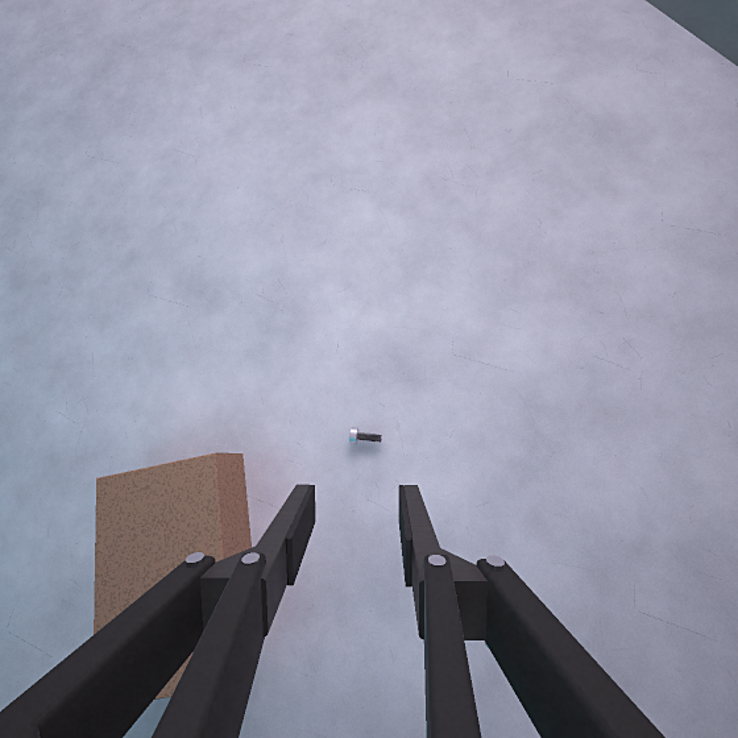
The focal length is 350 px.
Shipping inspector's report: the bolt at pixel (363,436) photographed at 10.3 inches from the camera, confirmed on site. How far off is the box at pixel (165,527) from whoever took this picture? 9.1 inches.
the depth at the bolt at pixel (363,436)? 10.3 inches.
